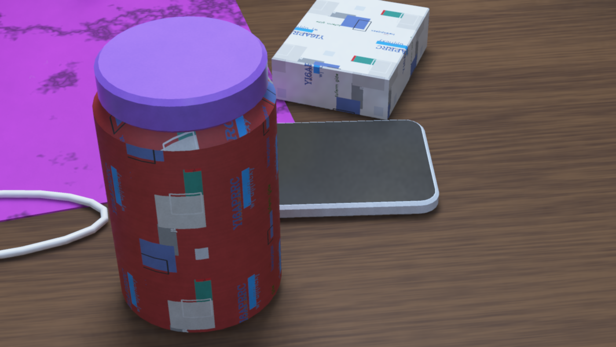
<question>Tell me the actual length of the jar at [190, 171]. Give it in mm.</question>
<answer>135 millimeters</answer>
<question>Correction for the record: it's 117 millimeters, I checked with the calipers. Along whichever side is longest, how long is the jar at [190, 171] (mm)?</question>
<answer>117 millimeters</answer>
